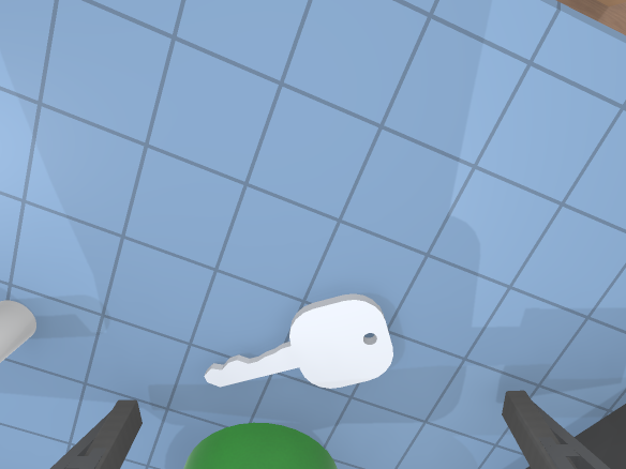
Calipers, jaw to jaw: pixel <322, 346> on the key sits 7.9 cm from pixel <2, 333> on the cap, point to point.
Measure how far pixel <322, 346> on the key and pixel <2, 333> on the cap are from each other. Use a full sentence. Measured in 3D, the distance from pixel <322, 346> on the key to pixel <2, 333> on the cap is 7.9 cm.
